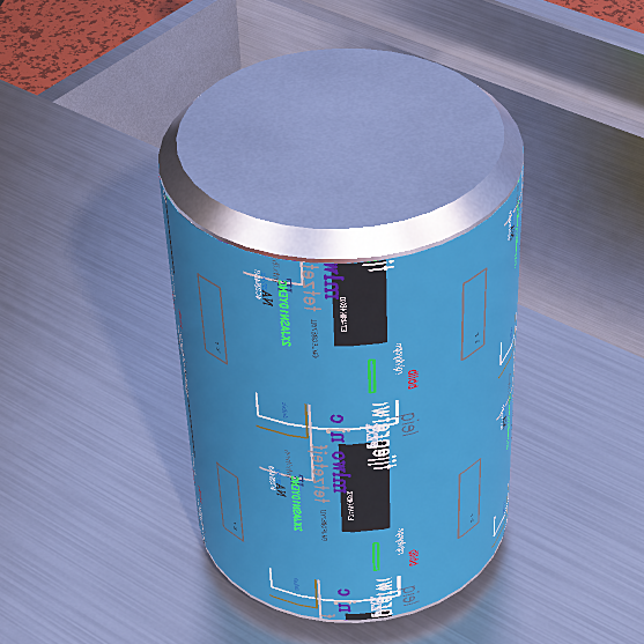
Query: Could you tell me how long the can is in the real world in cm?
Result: I make the can about 12.6 cm.
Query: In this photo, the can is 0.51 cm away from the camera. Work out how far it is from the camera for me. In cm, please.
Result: It looks closer to 33.6 cm, so I'd double-check that 0.51 cm.
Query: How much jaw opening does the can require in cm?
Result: My estimate is 7.1 cm.
